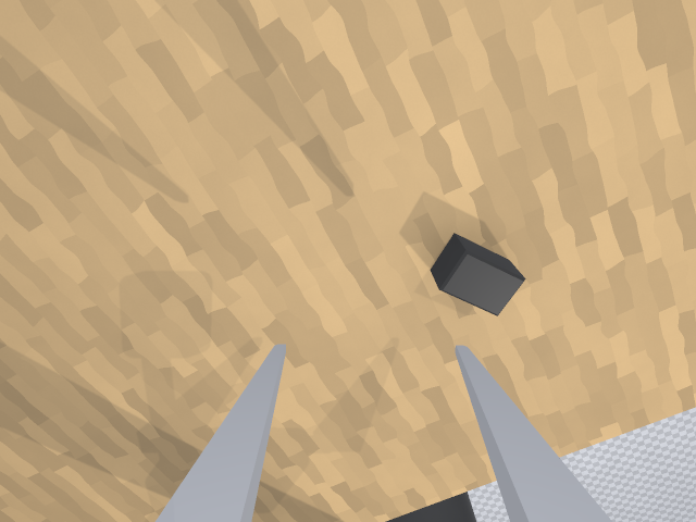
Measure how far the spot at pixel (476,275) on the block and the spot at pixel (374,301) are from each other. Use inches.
2.5 inches
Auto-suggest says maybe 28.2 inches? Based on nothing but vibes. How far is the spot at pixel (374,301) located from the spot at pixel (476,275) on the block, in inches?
2.5 inches
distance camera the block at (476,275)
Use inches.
8.7 inches
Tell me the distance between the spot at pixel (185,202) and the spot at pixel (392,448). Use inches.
8.6 inches
